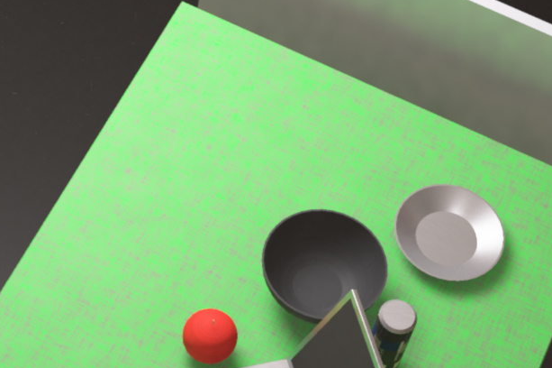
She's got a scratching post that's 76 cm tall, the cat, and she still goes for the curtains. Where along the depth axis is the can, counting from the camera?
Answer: Approximately 257 cm.
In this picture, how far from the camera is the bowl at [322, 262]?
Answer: Approximately 276 cm.
